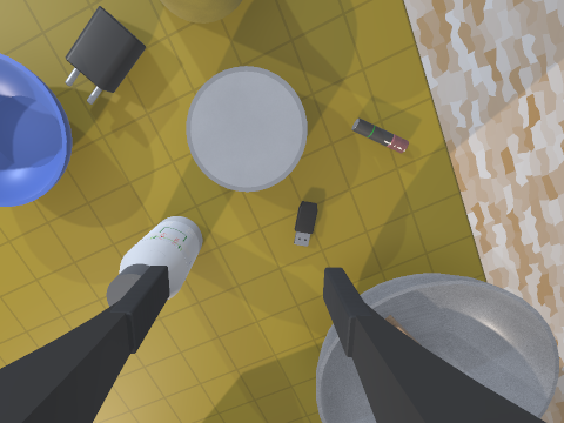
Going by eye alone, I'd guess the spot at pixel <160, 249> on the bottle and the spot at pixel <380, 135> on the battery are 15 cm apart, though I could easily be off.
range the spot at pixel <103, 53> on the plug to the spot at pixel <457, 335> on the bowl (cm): 37.3
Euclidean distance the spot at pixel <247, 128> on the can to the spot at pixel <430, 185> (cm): 16.2
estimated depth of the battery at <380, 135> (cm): 23.3
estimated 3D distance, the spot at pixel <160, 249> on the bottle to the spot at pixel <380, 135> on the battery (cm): 18.1
